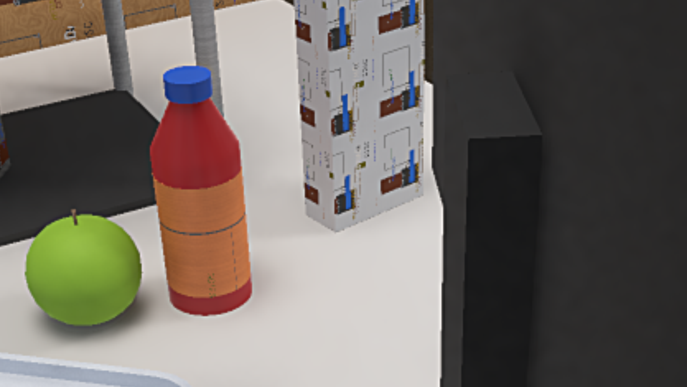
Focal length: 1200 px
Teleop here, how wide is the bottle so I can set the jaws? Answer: 5.6 cm
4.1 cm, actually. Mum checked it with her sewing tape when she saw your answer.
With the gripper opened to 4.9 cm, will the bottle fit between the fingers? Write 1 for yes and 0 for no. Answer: 1
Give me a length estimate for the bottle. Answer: 12.3 cm
